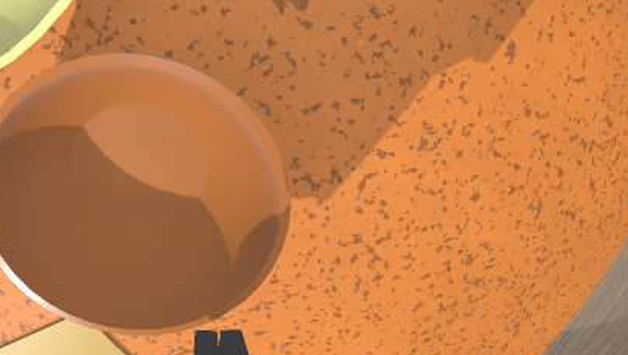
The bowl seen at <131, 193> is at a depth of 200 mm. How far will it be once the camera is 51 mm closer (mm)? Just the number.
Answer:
149
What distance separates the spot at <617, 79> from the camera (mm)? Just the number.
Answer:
252
